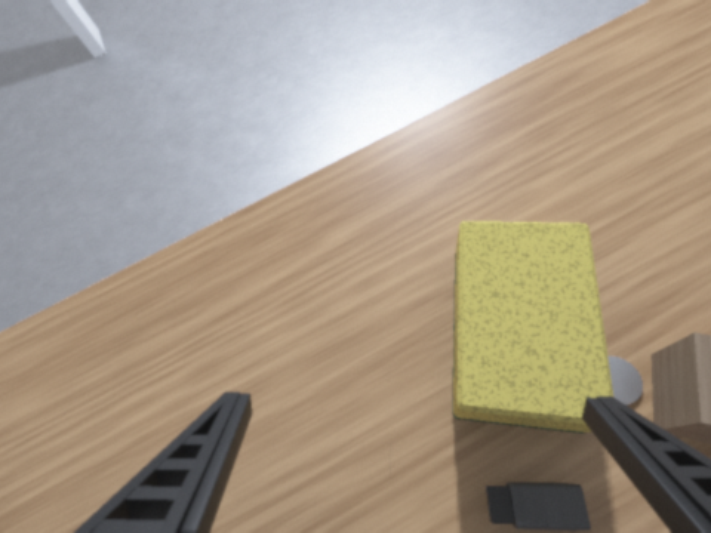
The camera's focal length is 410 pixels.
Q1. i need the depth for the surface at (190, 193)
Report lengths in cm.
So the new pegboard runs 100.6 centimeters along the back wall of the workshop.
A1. 115.9

